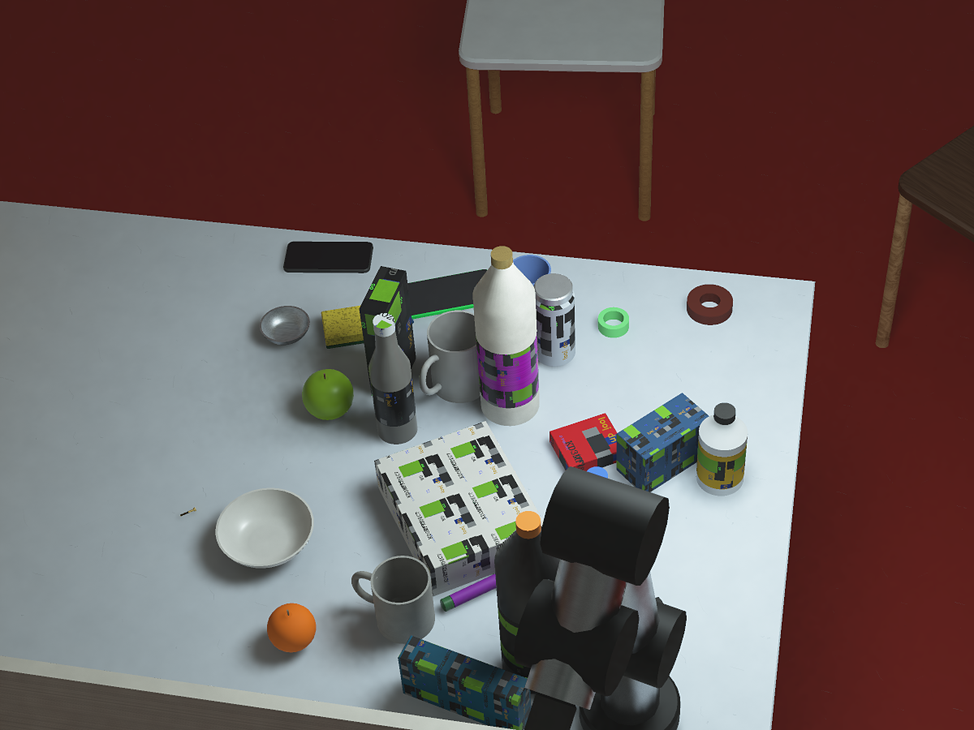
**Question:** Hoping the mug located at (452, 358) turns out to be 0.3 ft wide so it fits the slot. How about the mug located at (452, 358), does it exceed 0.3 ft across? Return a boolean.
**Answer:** false

